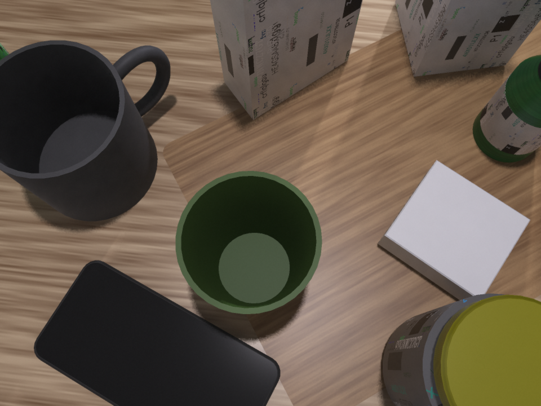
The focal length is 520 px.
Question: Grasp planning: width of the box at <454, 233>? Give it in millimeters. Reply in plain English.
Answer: roughly 71 mm

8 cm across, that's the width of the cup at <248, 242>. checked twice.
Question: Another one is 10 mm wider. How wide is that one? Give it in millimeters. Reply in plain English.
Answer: That would be 90 mm.

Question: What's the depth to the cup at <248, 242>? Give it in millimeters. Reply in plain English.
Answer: The depth is 369 mm.

